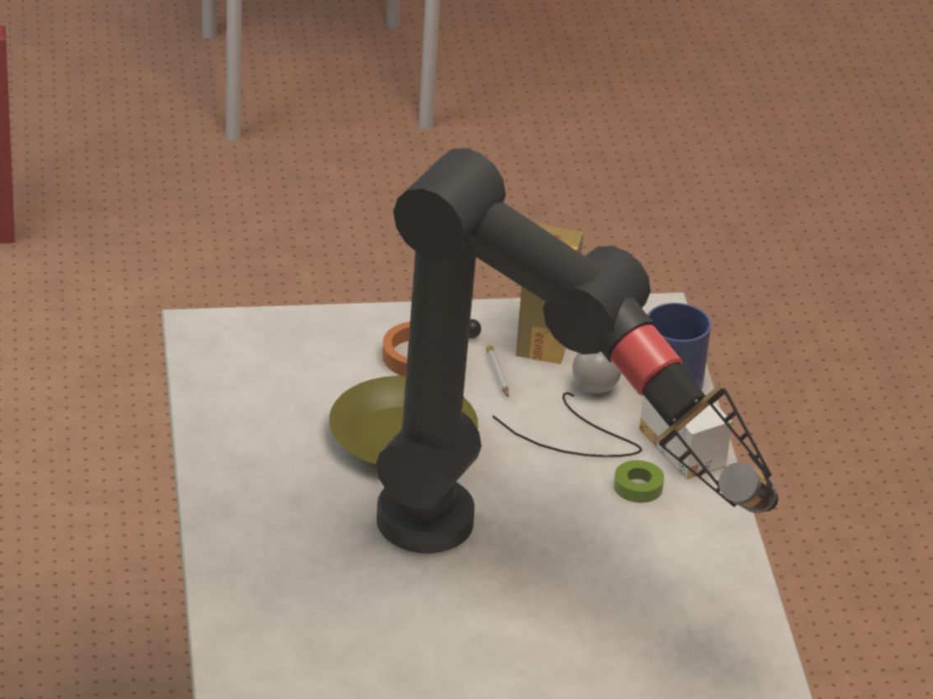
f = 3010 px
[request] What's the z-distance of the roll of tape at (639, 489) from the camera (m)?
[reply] About 3.87 metres
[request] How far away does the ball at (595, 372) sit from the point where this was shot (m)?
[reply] About 4.01 metres
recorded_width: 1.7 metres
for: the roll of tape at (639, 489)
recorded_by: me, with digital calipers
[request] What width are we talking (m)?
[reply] That 1.7 metres doesn't fit this picture. I'd estimate 0.06 metres.
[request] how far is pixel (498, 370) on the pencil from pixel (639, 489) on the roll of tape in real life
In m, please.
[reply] About 0.31 metres
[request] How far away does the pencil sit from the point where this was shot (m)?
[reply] About 4.07 metres
